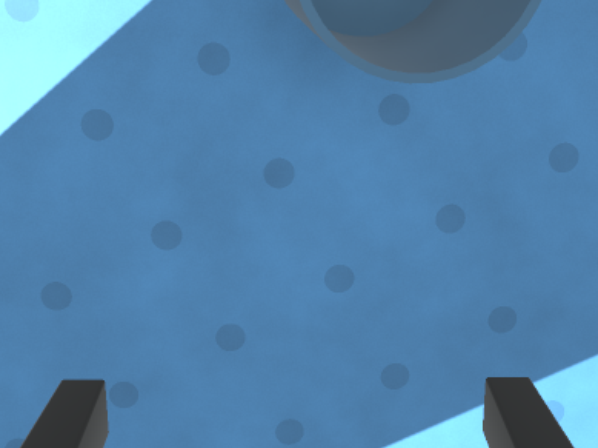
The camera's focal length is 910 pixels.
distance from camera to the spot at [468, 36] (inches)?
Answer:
11in
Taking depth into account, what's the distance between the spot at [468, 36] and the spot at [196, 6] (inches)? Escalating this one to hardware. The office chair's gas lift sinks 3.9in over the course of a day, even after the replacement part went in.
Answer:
5in
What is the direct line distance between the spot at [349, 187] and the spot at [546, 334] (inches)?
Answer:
5in
